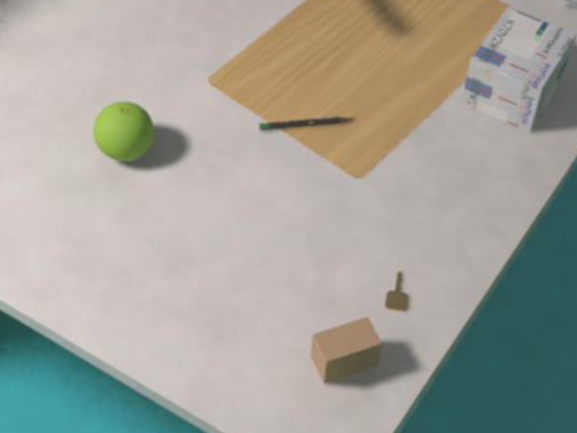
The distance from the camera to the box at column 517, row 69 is 1.73 m.
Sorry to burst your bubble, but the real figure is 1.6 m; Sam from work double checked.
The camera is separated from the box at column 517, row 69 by 1.6 m.
